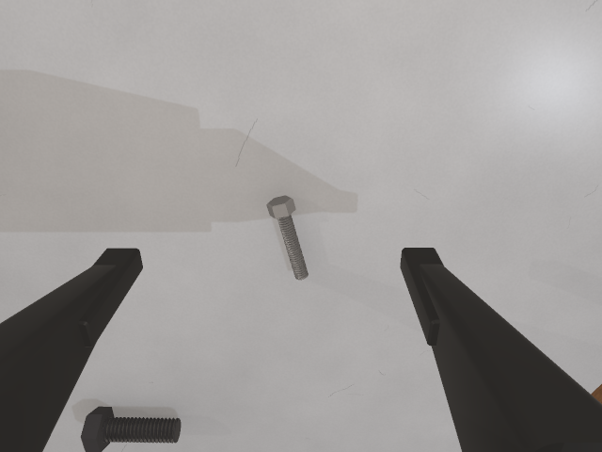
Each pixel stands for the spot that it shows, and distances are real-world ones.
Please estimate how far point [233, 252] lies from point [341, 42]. 8 cm
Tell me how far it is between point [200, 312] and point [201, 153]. 6 cm
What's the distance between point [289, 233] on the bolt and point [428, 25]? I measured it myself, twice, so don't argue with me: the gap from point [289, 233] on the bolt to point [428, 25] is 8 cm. 8 cm
